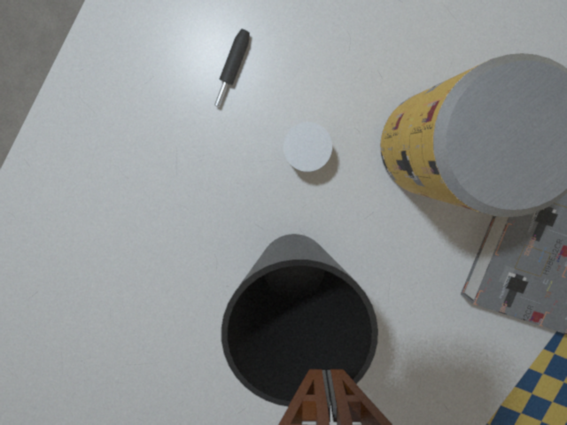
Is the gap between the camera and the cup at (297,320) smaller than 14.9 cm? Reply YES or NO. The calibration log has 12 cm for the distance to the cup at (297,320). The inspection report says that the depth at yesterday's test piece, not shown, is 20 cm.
YES
